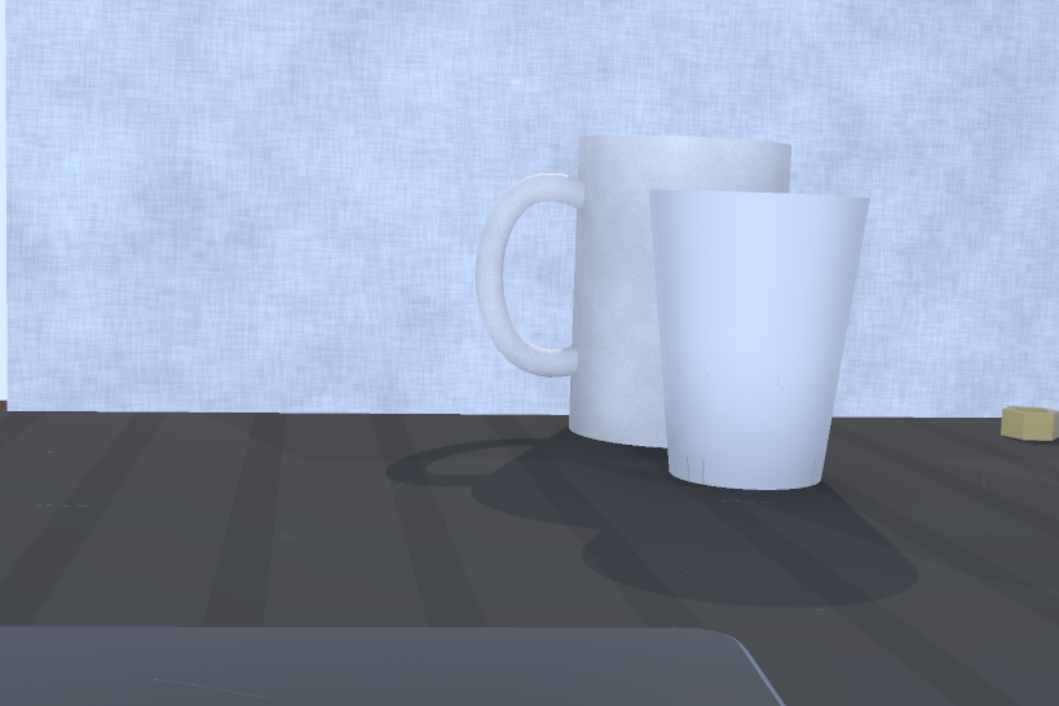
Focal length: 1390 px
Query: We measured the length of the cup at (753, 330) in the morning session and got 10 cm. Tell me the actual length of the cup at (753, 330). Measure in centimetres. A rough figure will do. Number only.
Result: 10
